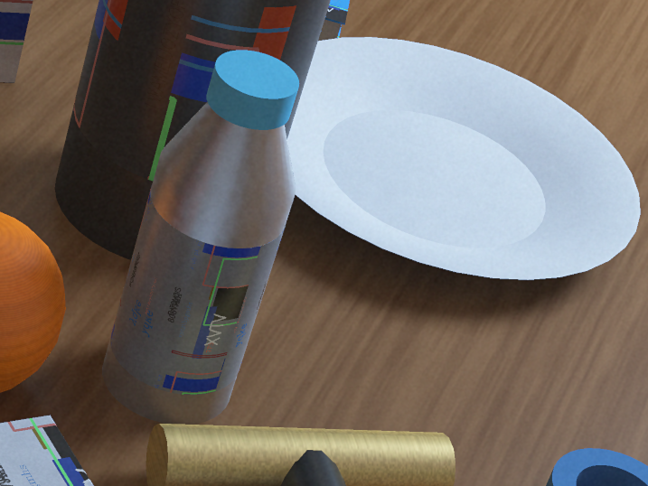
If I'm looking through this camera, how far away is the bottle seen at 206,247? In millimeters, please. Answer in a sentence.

The bottle seen at 206,247 sits 791 millimetres from the camera.

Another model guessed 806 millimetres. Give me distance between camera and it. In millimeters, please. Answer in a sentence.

In camera coordinates, the bottle seen at 206,247 has a depth of 791 millimetres.

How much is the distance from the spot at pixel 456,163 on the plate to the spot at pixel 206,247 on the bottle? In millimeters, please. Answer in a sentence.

Measured in 3D, the distance from the spot at pixel 456,163 on the plate to the spot at pixel 206,247 on the bottle is 265 millimetres.

